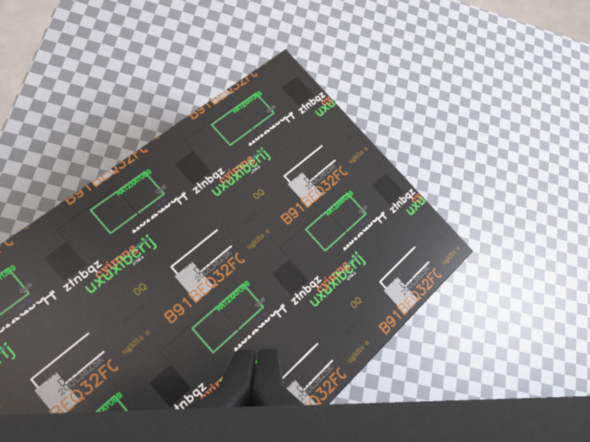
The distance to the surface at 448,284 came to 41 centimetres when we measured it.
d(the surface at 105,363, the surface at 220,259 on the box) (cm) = 7.8
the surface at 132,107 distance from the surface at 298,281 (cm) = 22.7
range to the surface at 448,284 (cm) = 41
